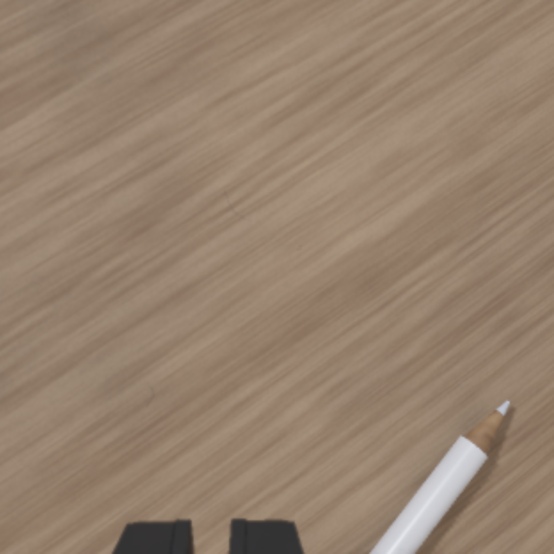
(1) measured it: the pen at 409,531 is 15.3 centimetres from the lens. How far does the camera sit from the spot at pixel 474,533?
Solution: 16.6 centimetres
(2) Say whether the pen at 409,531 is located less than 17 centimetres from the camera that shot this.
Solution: Yes
